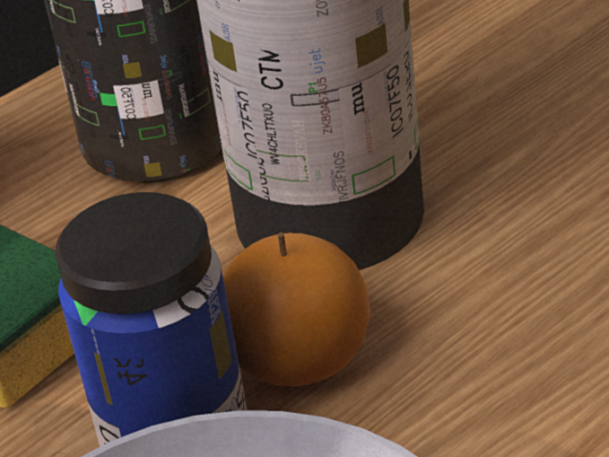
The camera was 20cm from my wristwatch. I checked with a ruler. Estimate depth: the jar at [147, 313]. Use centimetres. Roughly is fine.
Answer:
56cm.
